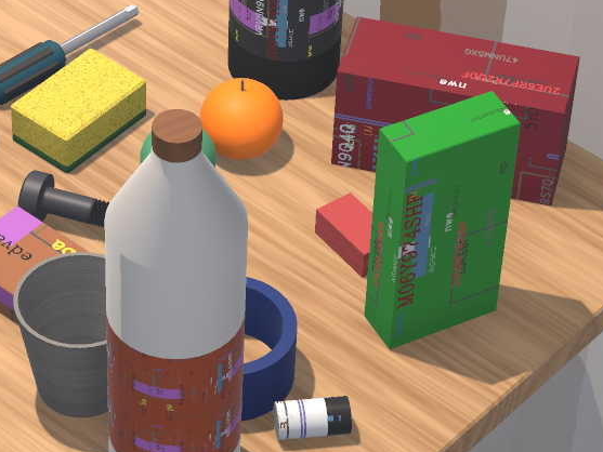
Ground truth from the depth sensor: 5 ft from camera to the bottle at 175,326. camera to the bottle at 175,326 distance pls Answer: 5 ft
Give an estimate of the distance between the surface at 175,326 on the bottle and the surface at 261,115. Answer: 1 ft
